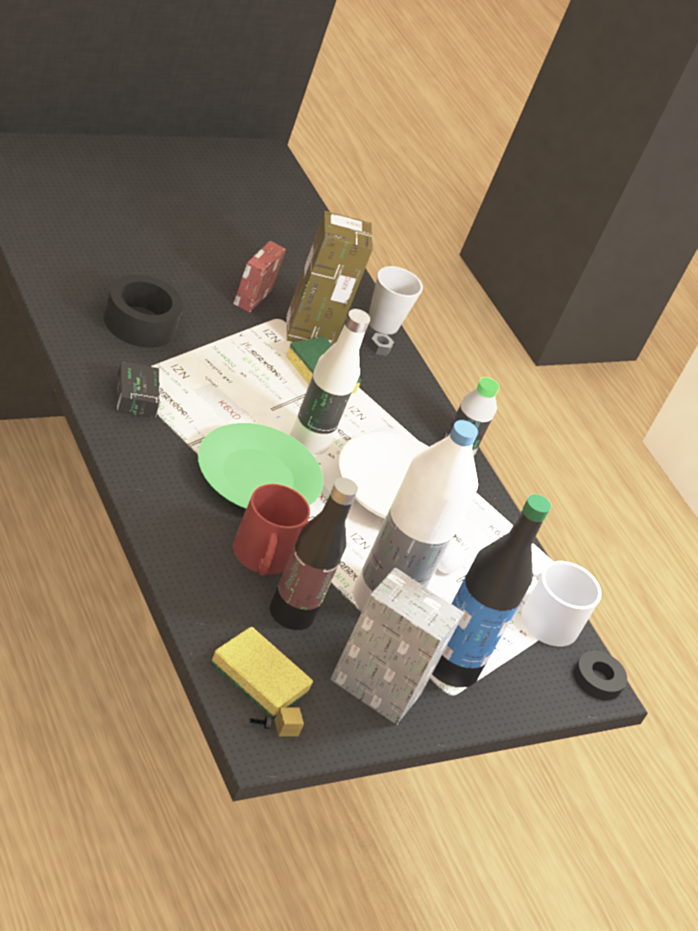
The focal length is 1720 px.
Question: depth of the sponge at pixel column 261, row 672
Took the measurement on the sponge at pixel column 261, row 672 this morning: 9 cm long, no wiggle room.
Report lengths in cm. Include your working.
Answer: True size = 9.0 cm, as given
Edges: (228, 642), (295, 702)
Apparent size = √((295 − 228)² + (702 − 642)²) = 90 px
Depth = focal length × true size ÷ apparent size = 1720 × 9.0 ÷ 90 = 172.0 cm
